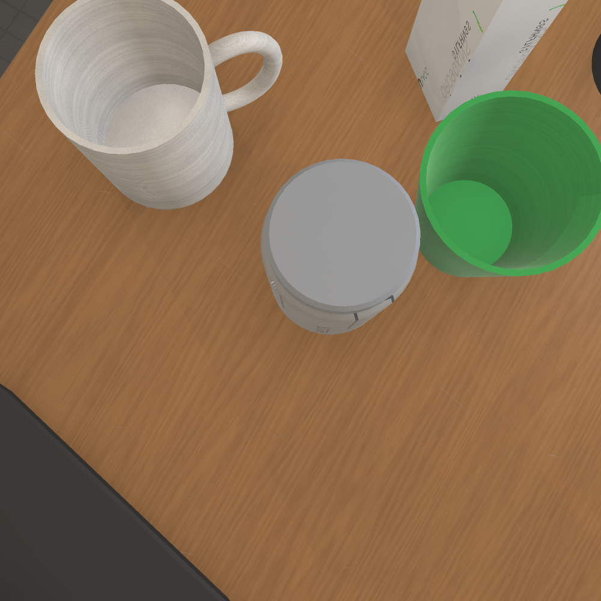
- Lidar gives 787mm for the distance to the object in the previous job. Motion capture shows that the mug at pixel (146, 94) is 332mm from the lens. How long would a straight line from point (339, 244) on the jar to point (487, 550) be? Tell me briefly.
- Straight line: 186mm.
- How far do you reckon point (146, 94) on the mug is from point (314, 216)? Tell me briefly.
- Straight line: 161mm.
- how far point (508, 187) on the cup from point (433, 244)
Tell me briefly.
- 72mm
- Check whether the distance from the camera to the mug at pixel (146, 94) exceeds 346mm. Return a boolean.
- false
